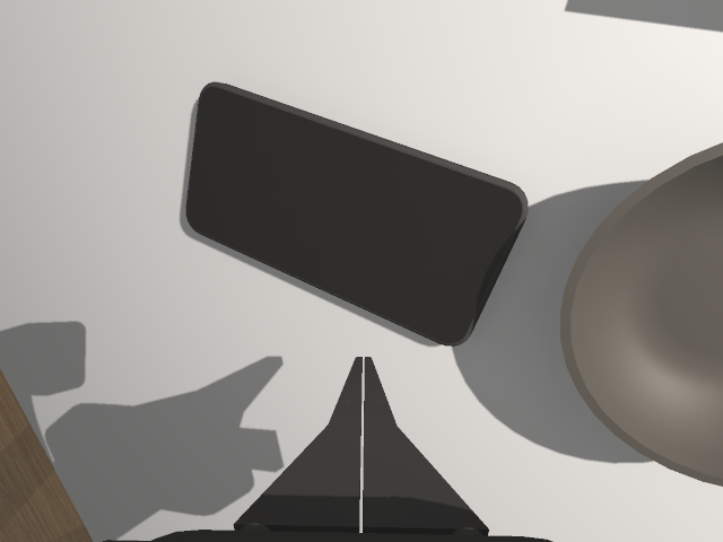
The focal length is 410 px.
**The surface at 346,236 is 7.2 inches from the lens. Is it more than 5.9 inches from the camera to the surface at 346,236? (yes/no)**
yes

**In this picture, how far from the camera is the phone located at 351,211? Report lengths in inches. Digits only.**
7

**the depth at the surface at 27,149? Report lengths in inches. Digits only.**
10

